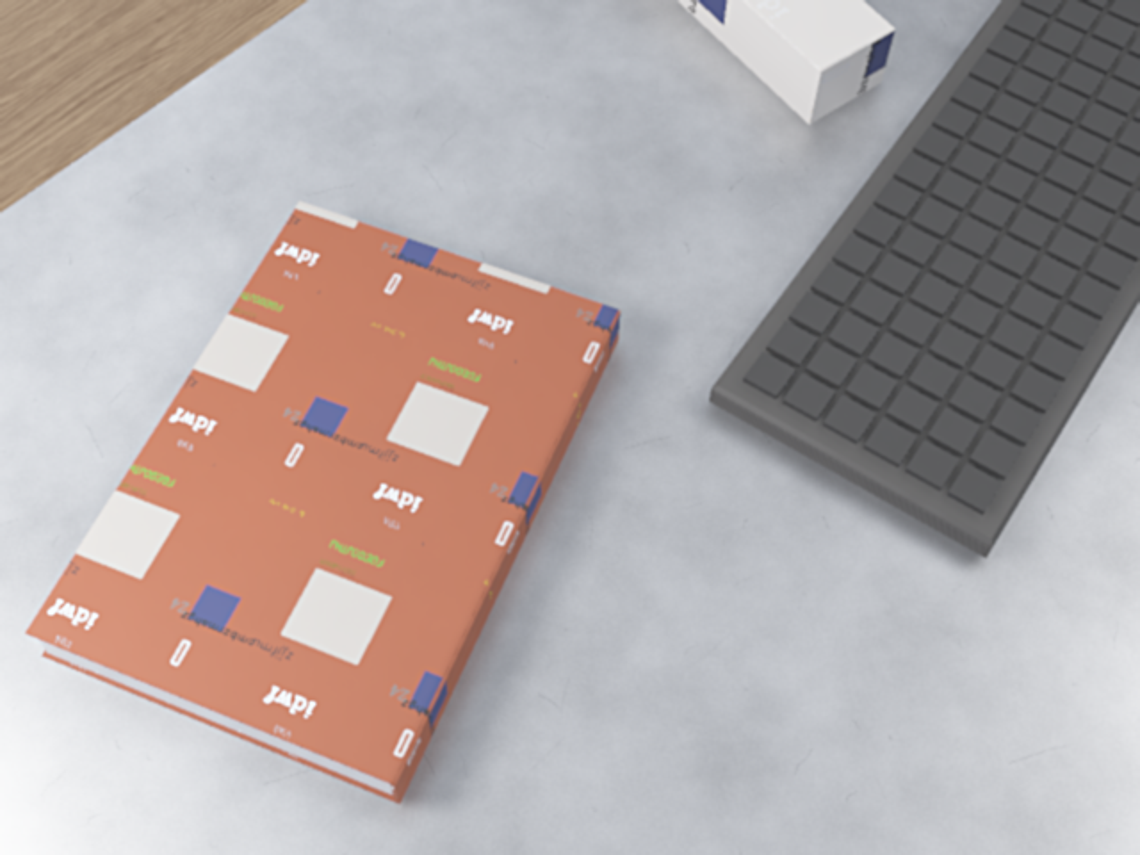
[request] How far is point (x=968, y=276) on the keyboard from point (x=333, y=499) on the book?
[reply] About 288mm, straight-line.
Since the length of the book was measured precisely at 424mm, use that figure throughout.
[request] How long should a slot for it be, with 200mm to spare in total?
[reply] It works out to 624mm.
